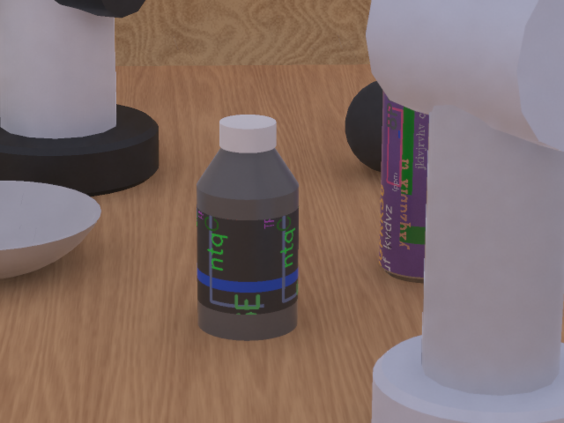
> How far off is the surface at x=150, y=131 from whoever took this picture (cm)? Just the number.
123.5
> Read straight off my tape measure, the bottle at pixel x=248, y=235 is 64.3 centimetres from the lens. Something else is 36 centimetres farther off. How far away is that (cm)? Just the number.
100.3
